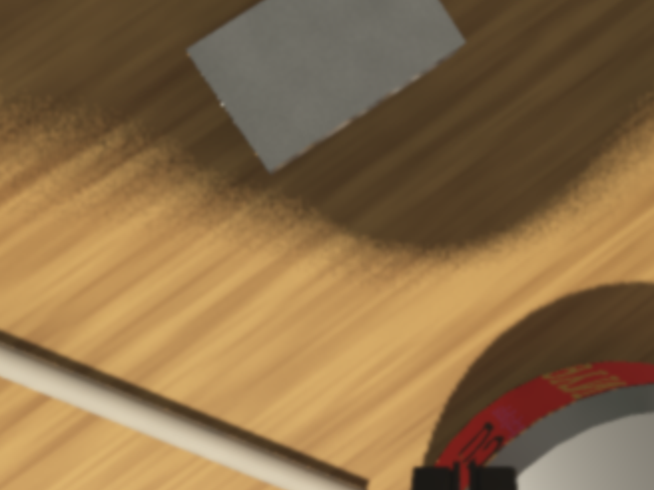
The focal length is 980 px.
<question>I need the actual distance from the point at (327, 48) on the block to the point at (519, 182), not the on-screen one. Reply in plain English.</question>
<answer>Between the point at (327, 48) on the block and the point at (519, 182), the distance is 4.7 centimeters.</answer>
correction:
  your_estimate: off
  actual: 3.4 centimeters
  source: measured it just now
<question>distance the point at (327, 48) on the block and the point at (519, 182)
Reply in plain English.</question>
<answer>The direct distance between the point at (327, 48) on the block and the point at (519, 182) works out to 3.4 centimeters.</answer>
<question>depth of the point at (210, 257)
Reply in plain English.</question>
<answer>The range from the camera to the point at (210, 257) is 13.9 centimeters.</answer>
